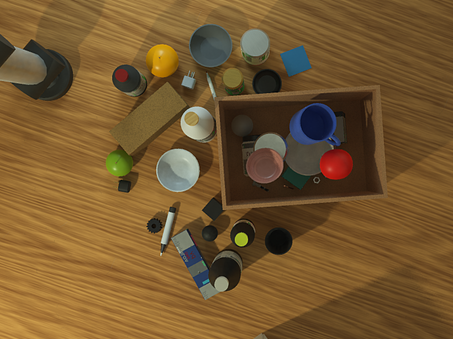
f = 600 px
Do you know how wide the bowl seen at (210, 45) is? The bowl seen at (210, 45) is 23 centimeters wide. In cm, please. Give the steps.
Actual size = 23.0 cm (your figure)
Answer: 23.0 cm
